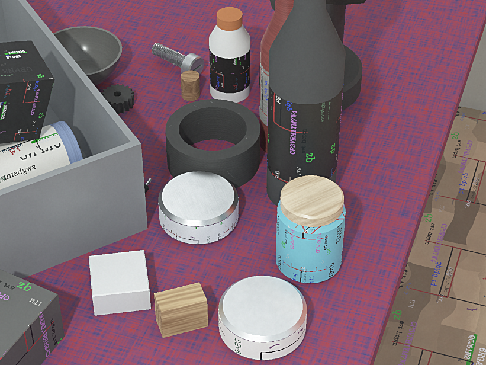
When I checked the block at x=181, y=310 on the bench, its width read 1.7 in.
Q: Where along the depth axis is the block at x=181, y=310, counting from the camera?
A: 36.8 in
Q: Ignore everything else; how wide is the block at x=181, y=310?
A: 1.7 in
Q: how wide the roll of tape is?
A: 3.4 in
